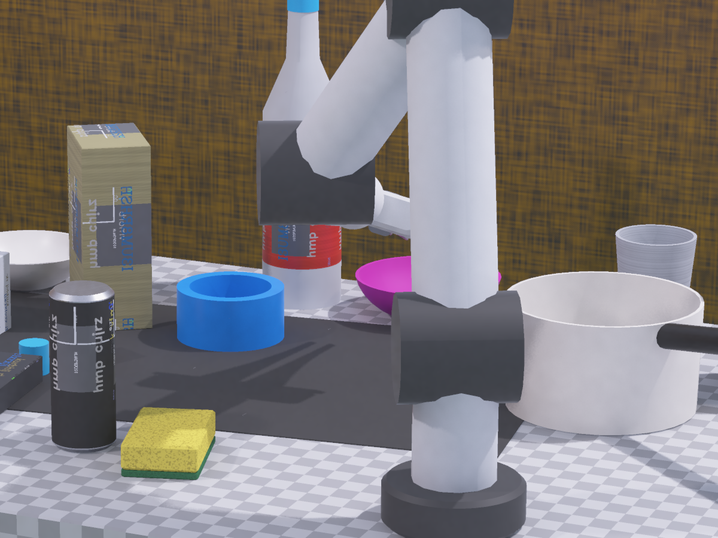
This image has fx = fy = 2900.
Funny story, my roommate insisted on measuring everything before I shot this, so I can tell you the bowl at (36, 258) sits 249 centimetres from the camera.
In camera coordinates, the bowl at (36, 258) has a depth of 249 centimetres.
